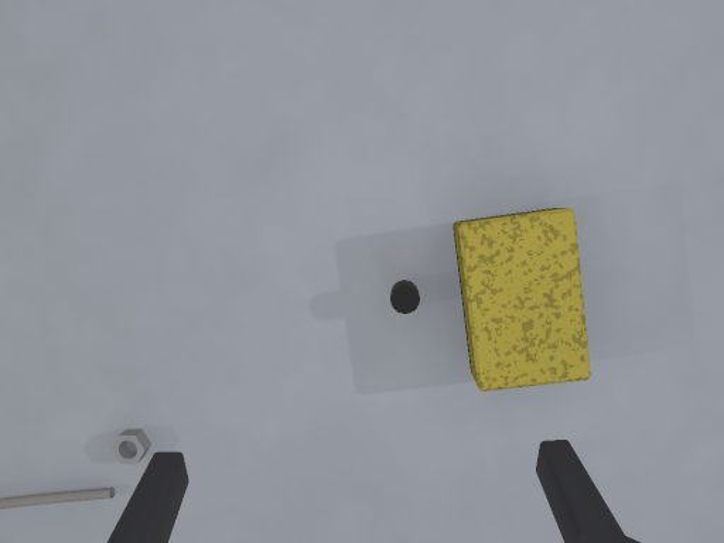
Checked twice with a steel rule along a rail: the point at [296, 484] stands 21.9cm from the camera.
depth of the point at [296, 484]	21.9cm
